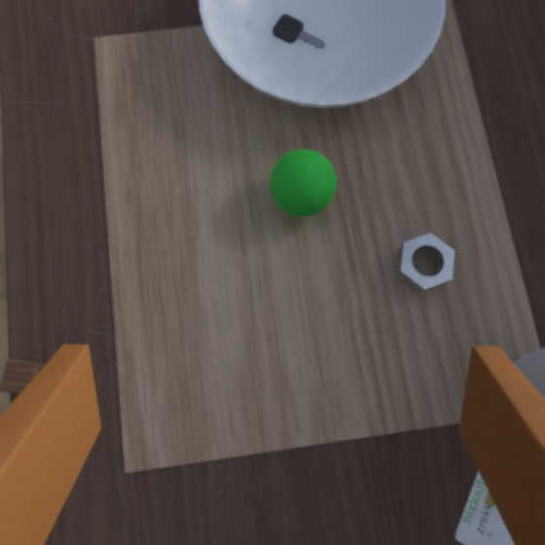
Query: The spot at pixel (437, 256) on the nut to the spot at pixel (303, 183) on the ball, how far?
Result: 120 mm.
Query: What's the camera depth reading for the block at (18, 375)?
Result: 364 mm.
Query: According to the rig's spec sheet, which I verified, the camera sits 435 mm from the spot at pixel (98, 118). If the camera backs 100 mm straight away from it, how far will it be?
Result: 535 mm.
